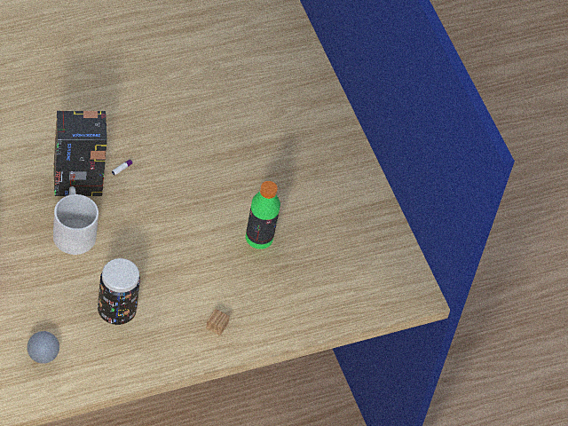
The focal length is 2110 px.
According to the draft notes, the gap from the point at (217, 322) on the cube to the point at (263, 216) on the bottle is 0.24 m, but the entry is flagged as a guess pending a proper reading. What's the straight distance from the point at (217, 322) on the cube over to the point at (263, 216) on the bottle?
About 0.21 m
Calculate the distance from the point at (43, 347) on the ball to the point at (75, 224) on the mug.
About 0.31 m
